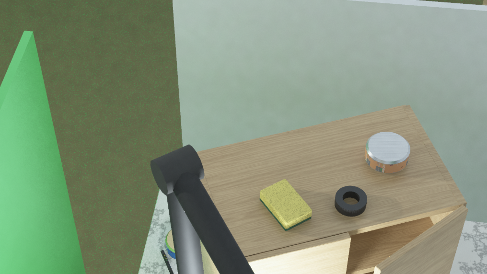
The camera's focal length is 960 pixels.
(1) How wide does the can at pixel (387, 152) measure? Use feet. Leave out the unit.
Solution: 0.3
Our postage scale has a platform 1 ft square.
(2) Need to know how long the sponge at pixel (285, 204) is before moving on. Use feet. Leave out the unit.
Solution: 0.3
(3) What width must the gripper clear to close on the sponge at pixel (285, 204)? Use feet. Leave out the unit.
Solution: 0.2
